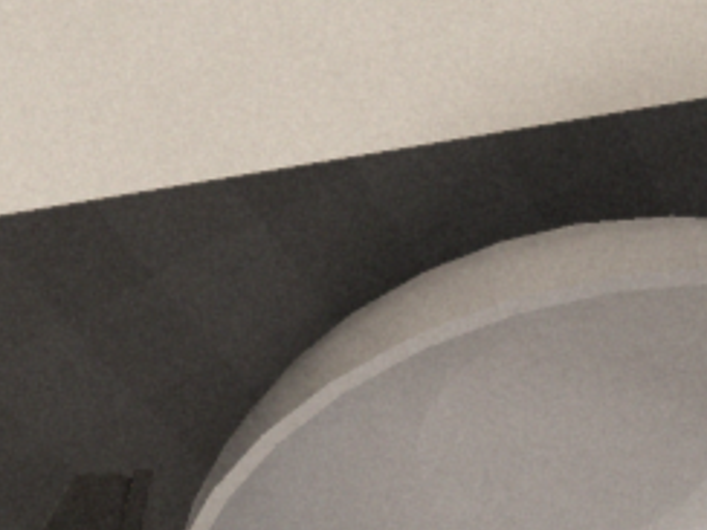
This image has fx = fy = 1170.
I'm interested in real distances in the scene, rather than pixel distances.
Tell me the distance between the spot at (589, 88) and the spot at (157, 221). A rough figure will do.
0.09 m.
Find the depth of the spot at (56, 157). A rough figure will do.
0.23 m.
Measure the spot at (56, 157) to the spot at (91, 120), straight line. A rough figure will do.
0.01 m.
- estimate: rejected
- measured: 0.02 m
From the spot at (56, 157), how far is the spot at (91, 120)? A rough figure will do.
0.02 m.
